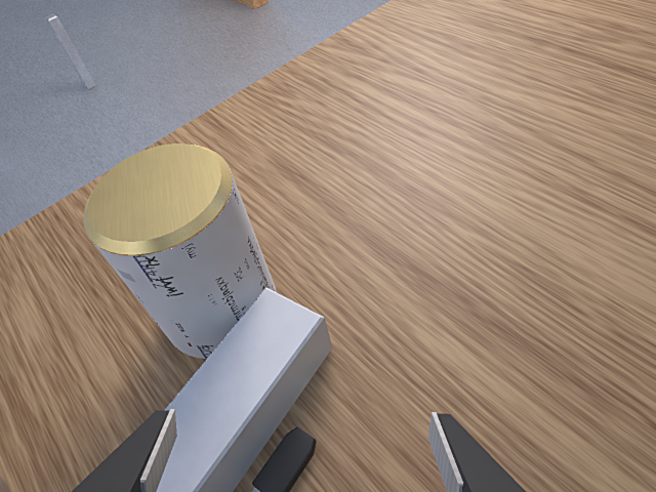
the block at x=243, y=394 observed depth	24 cm
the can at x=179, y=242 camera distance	21 cm
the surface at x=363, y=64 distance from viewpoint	48 cm
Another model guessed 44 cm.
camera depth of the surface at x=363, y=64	48 cm
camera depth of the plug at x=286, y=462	25 cm
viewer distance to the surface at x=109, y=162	157 cm
